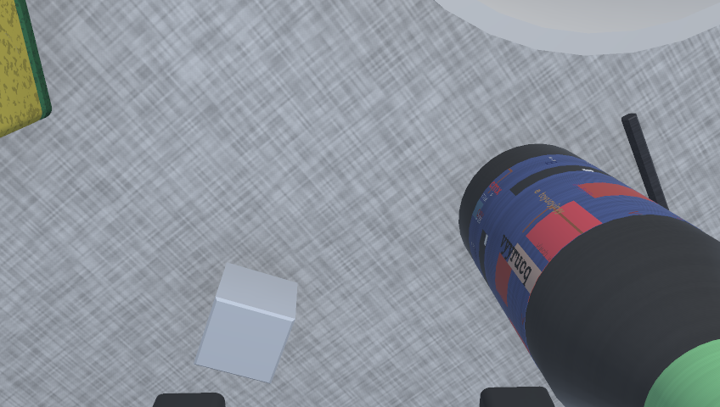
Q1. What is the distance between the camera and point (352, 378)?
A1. Roughly 22.7cm from the viewpoint.

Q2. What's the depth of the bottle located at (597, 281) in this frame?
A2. Roughly 12.2cm from the viewpoint.

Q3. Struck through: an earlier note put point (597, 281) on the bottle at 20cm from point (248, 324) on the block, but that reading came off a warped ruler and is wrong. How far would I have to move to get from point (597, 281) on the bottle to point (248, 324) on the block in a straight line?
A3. My estimate is 10.9cm.

